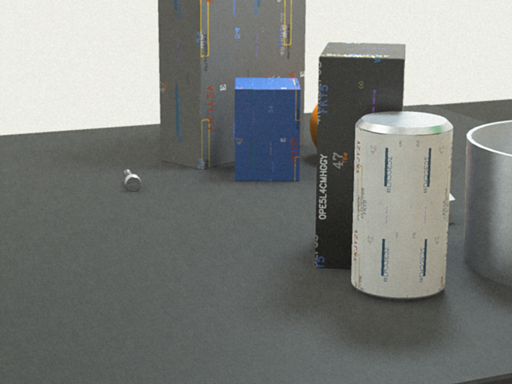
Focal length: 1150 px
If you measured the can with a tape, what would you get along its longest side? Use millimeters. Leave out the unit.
131
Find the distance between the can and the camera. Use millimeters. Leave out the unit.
768
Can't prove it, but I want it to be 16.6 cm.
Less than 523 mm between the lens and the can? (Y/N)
N
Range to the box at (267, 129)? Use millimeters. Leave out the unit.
1106
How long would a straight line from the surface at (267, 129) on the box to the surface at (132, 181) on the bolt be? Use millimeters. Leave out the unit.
139
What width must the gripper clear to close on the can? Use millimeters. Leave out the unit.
64
